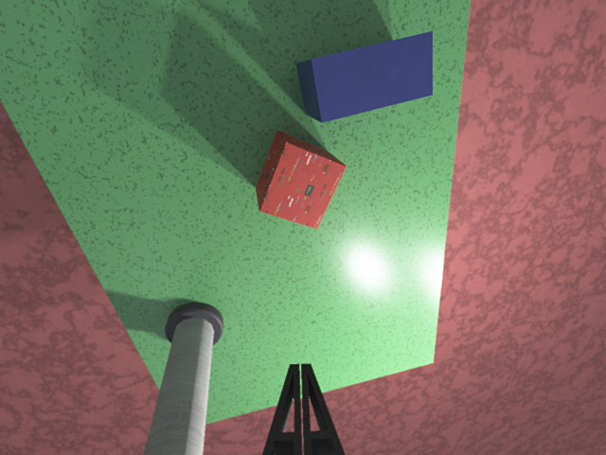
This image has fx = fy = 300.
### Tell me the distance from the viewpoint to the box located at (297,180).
about 13.5 in

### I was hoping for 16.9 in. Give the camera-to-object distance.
about 13.5 in

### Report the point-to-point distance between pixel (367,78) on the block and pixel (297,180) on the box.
about 5 in

